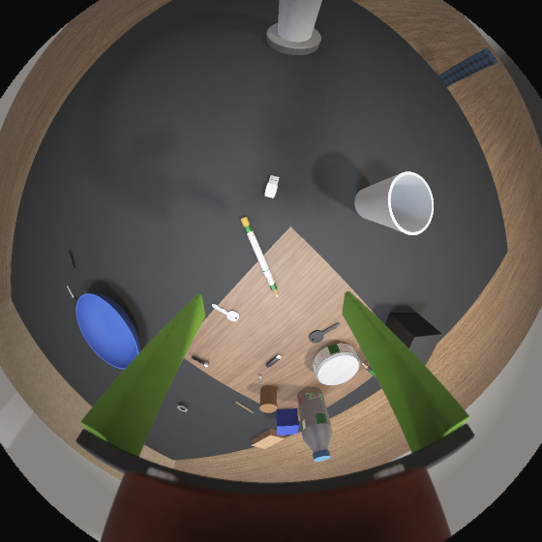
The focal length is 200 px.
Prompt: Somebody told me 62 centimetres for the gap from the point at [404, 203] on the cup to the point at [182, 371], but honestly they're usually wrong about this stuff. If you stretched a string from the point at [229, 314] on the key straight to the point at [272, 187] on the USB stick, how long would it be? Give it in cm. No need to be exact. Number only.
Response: 20

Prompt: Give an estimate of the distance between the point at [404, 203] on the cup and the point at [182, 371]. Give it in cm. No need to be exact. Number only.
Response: 49

